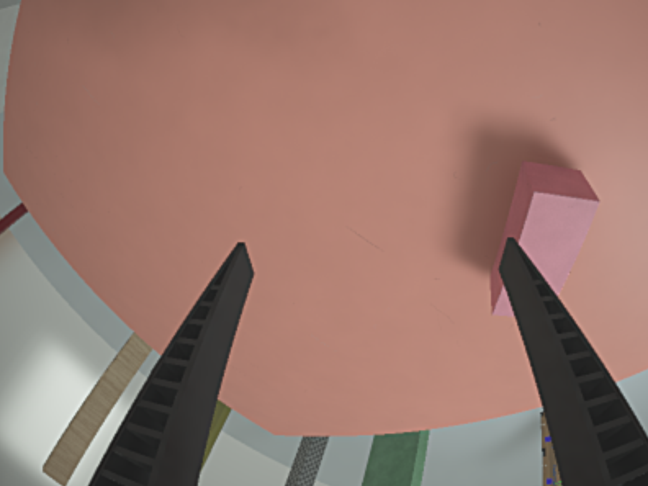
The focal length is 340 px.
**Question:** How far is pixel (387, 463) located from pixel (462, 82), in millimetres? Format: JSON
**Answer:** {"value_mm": 1729}

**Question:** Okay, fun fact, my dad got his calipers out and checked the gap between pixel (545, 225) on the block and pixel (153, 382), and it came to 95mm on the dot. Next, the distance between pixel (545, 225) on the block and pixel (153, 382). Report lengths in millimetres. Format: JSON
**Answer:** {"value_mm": 95}

